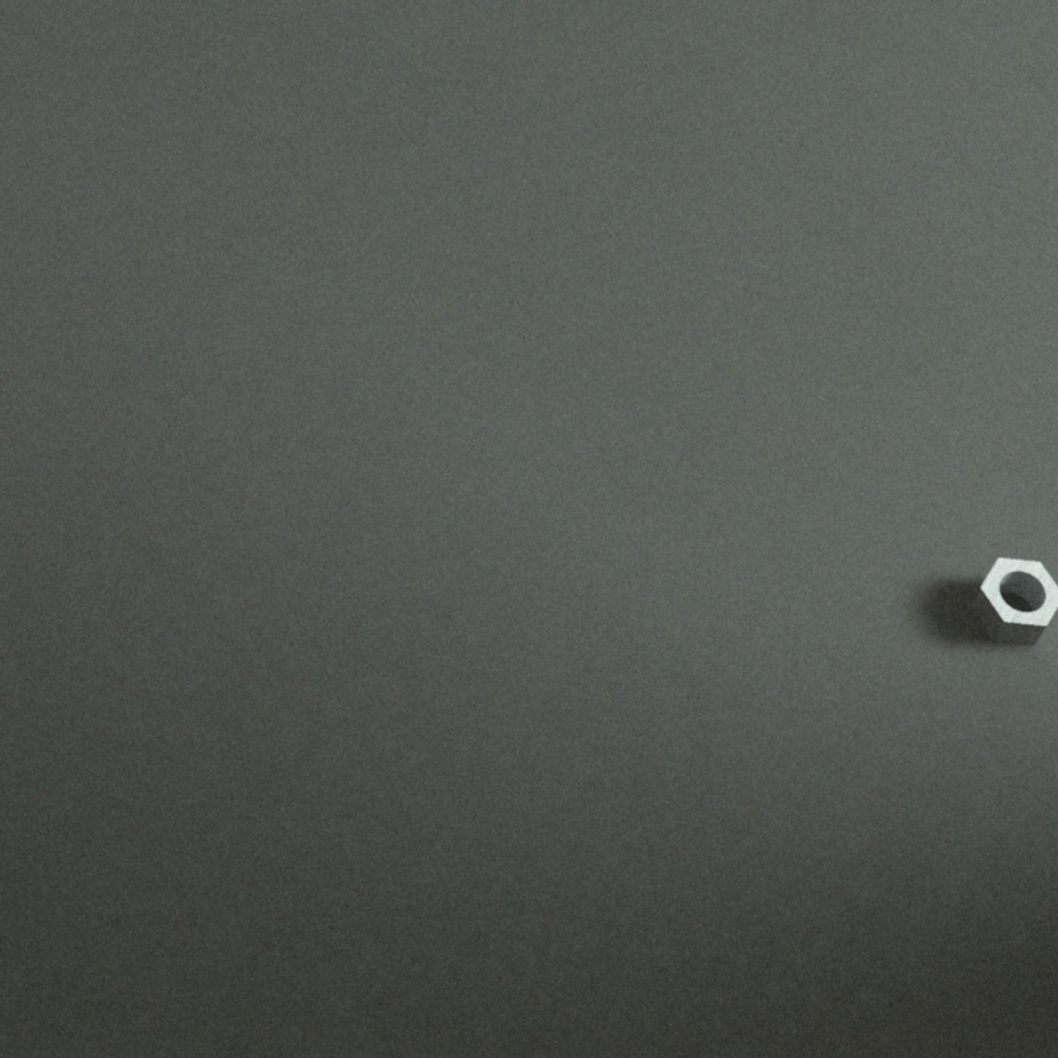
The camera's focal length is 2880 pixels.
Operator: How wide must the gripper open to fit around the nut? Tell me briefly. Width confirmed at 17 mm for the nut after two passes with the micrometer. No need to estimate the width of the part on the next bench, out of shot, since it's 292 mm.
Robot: The answer is 17 mm.
